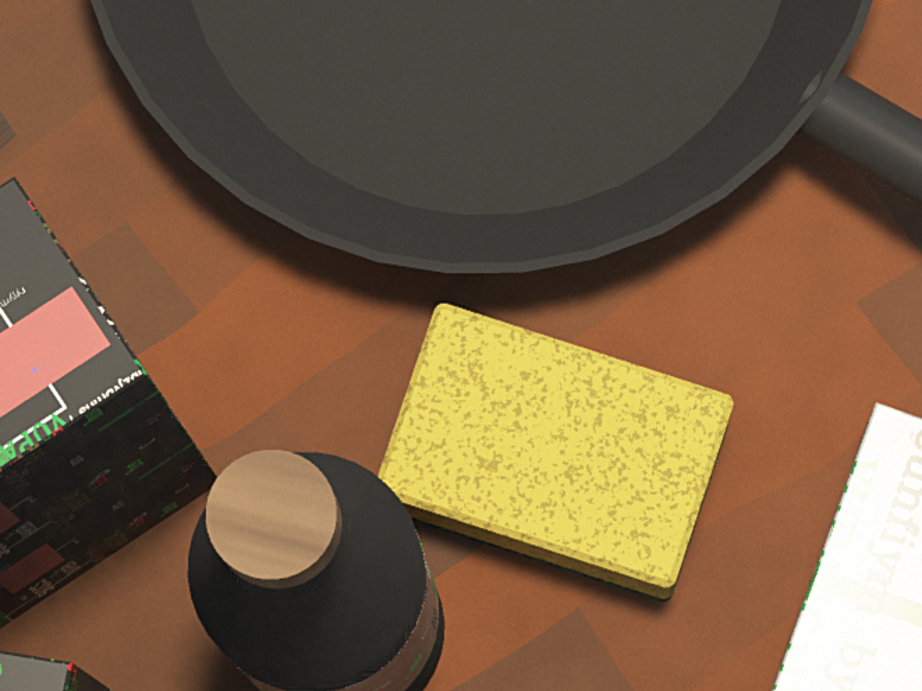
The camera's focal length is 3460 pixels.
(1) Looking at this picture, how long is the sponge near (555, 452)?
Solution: approximately 9 cm
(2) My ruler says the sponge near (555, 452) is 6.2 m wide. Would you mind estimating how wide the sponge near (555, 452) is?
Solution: About 6.2 cm, going by the photo. Is 6.2 m a typo?
